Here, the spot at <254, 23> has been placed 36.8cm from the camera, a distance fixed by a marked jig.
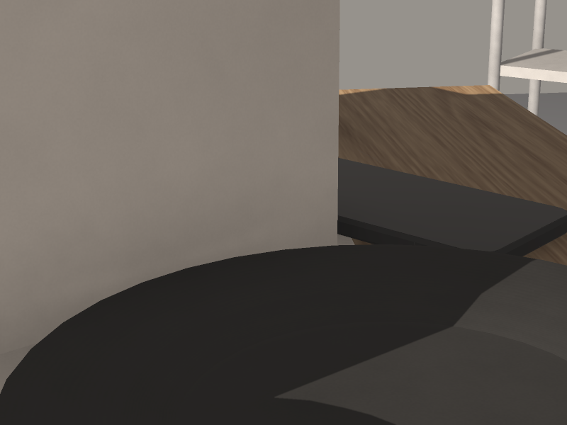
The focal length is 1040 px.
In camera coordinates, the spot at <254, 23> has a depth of 36.8cm.
